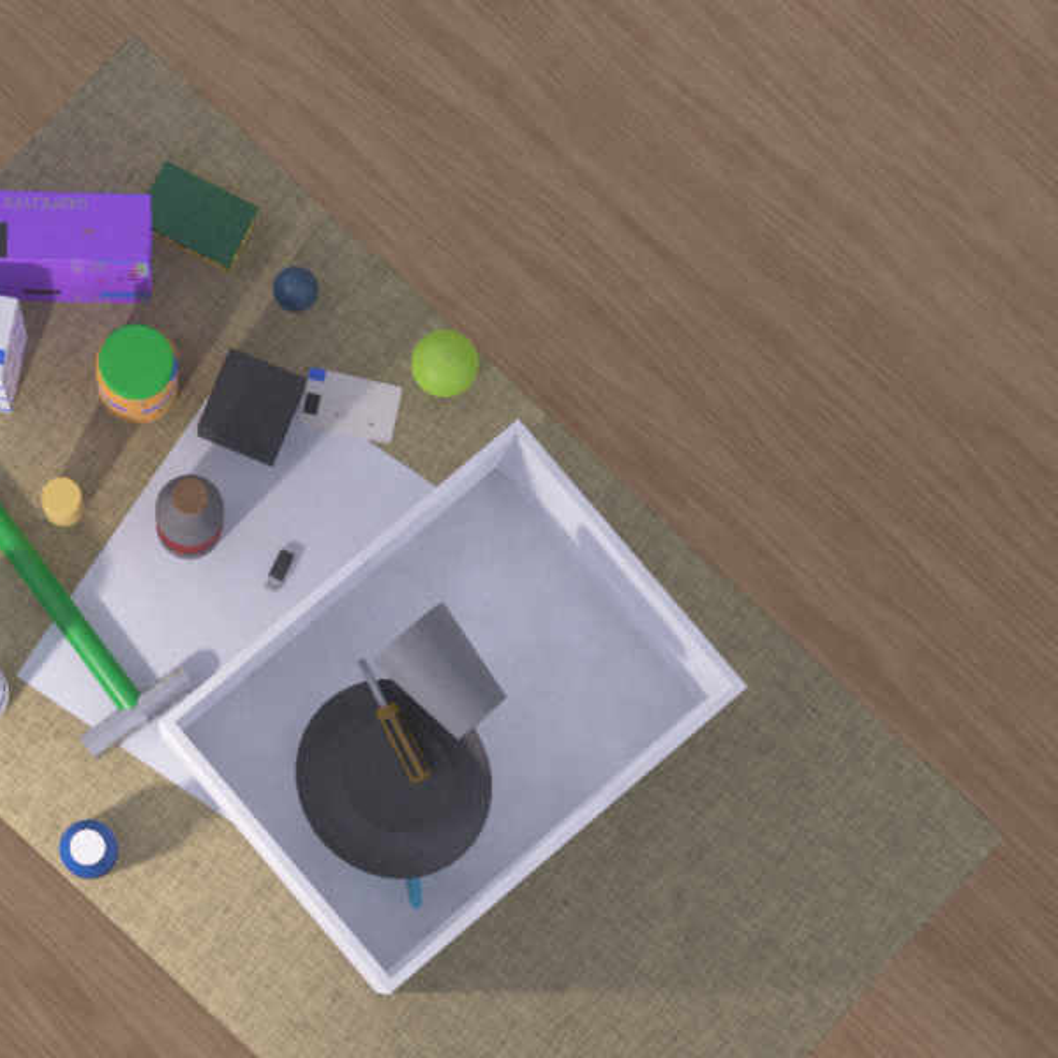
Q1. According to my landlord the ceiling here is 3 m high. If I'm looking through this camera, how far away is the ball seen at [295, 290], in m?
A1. 3.54 m

